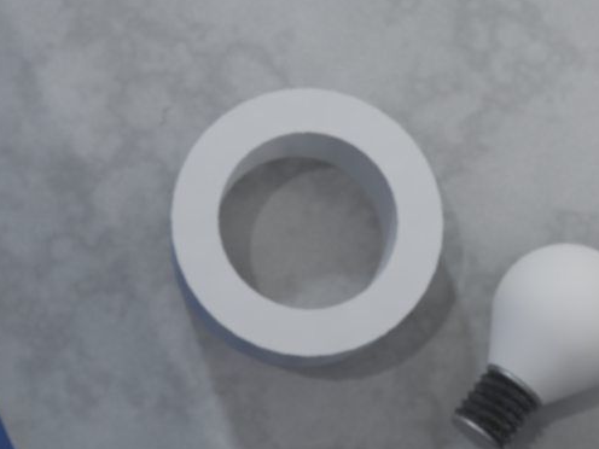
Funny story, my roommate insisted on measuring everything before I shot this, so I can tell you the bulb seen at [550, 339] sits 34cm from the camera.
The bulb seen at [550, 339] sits 34cm from the camera.
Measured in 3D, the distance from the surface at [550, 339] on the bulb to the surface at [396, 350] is 4cm.
